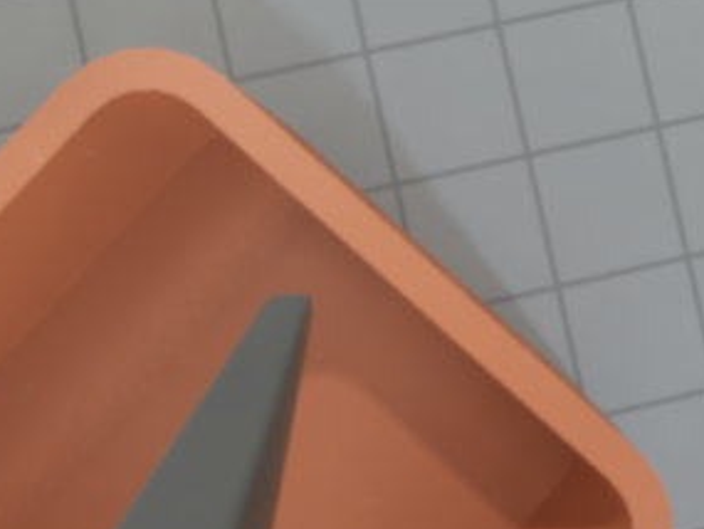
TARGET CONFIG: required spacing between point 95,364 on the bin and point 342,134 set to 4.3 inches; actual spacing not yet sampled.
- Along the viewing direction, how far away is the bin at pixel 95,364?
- about 8.6 inches
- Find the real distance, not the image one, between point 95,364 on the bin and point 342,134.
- about 3.1 inches
